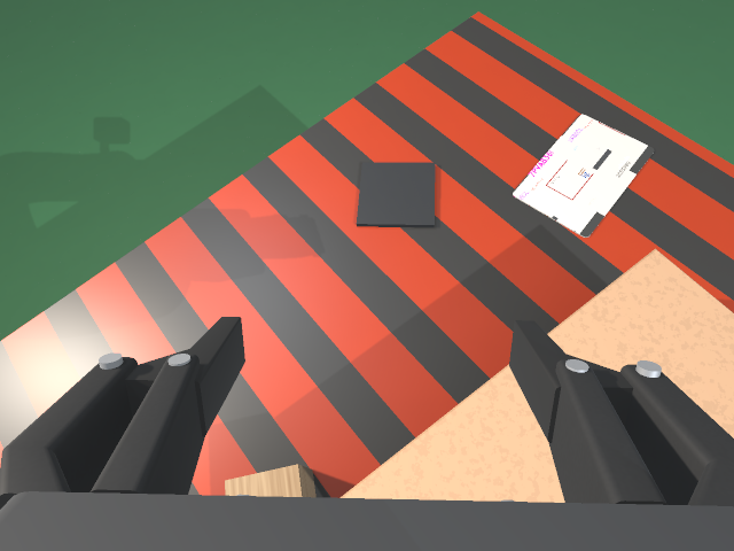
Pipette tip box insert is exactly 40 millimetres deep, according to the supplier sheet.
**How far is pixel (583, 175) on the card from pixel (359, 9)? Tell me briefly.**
Roughly 1458 millimetres.

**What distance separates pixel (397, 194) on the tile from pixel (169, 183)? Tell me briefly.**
roughly 1130 millimetres

